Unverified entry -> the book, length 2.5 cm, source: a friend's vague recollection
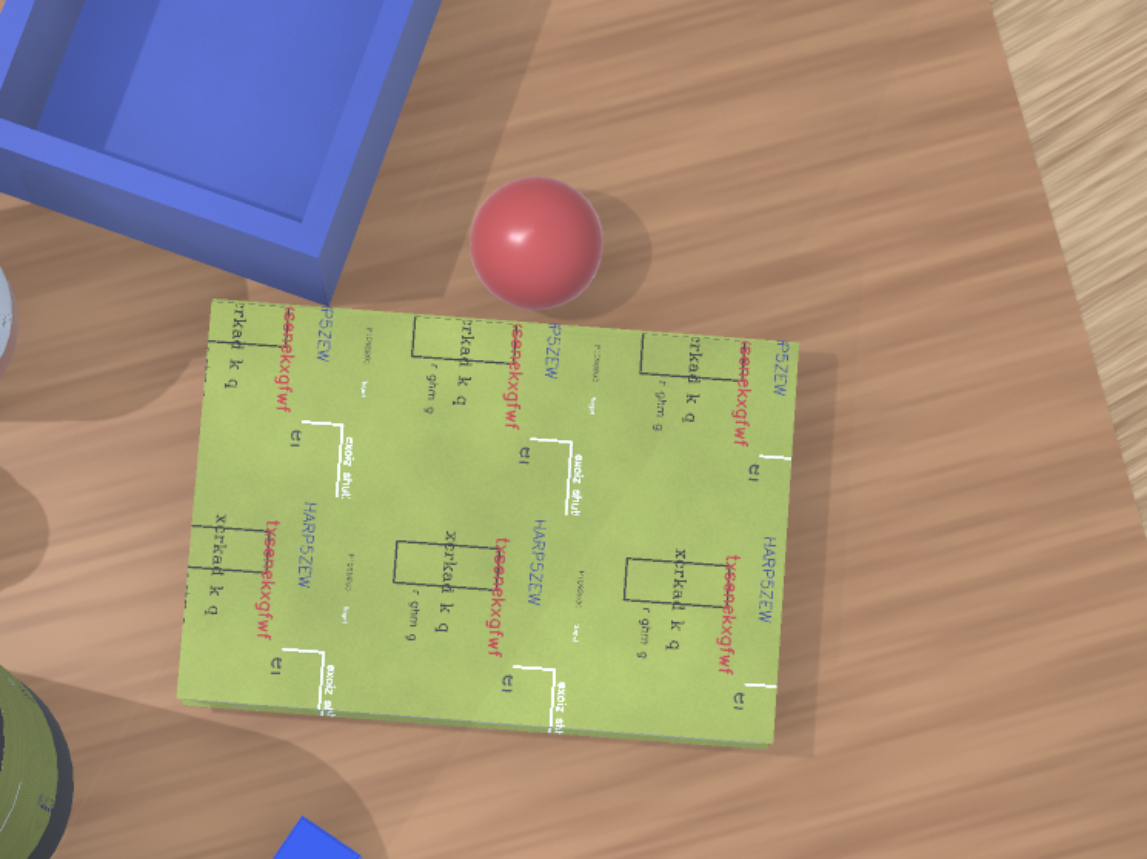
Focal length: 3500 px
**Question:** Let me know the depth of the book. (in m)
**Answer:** 1.03 m

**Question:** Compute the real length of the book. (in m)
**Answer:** 0.174 m

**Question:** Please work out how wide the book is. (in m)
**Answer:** 0.121 m

